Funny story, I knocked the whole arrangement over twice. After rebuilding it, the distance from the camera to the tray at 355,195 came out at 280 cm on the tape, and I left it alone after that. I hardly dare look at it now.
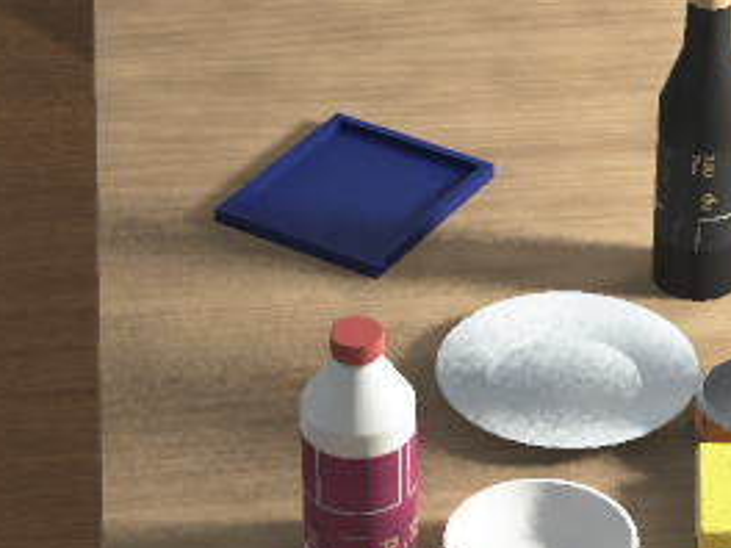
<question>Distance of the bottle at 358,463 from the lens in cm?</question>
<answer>227cm</answer>
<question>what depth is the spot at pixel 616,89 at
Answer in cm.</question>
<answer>296cm</answer>
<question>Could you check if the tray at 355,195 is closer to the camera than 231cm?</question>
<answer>No</answer>
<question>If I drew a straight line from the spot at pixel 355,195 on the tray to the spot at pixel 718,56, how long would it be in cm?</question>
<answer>43cm</answer>
